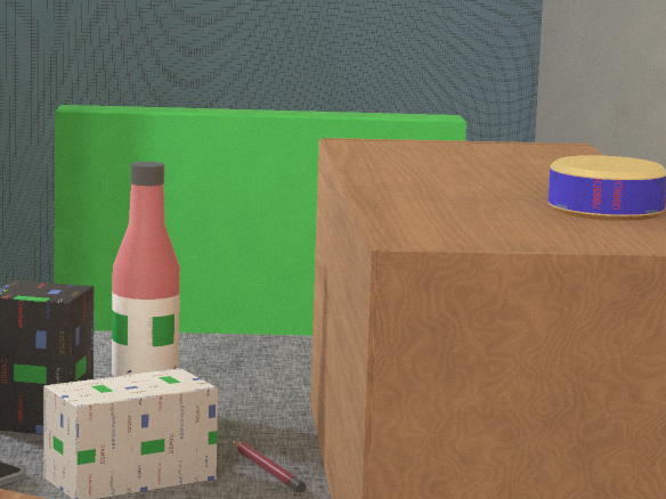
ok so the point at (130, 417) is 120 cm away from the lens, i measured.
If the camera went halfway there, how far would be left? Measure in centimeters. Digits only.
60
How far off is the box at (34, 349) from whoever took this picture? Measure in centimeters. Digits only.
131.9
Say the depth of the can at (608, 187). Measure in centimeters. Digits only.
108.3
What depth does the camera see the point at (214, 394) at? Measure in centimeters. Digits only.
123.2
